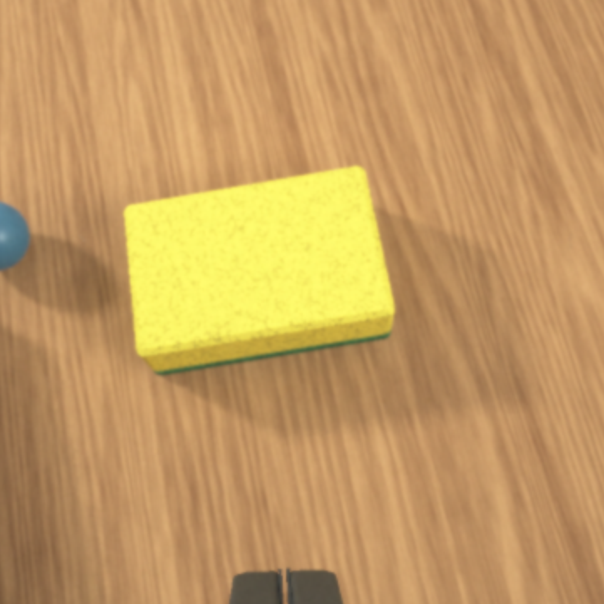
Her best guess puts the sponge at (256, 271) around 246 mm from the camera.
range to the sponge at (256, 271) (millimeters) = 299
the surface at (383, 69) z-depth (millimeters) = 358
